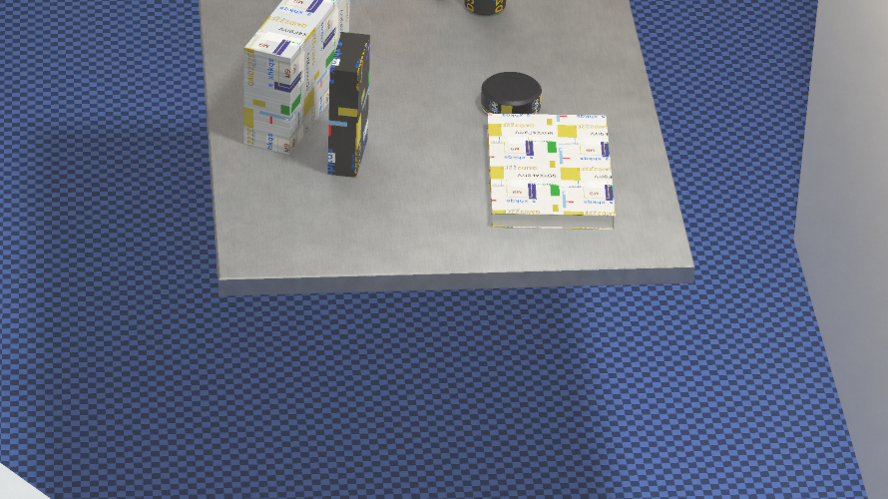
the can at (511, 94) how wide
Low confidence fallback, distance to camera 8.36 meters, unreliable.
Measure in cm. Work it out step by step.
Distance from the camera ≈ 533.3 cm
Endpoints: (481, 93), (541, 93)
Span in the image = 541 - 481 = 60 px
Focal length ≈ 3800 px
True span = distance from the camera · span in the image / focal length = 533.3 · 60 / 3800 = 8.4 cm
